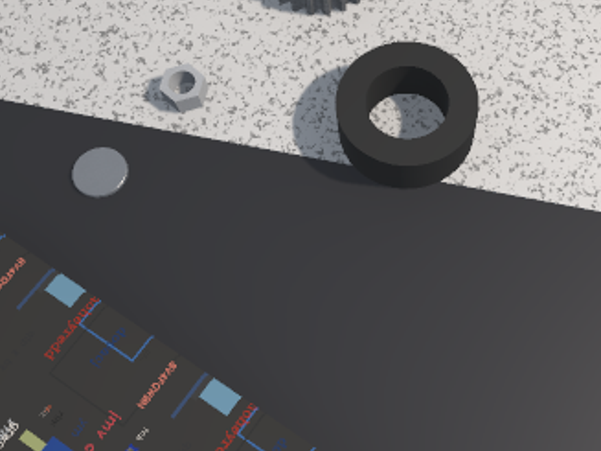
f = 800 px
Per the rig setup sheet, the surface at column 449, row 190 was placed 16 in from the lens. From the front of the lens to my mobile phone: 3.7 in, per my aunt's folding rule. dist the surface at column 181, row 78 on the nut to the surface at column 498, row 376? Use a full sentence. The distance from the surface at column 181, row 78 on the nut to the surface at column 498, row 376 is 9 in.
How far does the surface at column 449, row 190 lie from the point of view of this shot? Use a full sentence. Relative to the camera, the surface at column 449, row 190 sits at a depth of 16 in.
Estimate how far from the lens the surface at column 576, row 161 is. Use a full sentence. Along the camera's viewing axis, the surface at column 576, row 161 is 16 in out.
